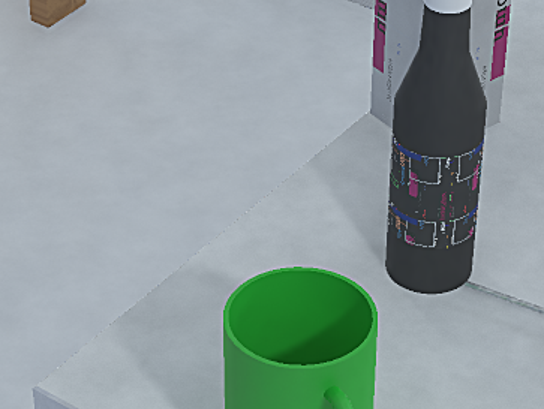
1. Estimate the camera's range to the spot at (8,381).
101.8 inches
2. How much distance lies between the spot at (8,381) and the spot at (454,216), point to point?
56 inches
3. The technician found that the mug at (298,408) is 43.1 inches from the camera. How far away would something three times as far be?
129.3 inches
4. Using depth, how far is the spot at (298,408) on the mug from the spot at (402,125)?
9 inches
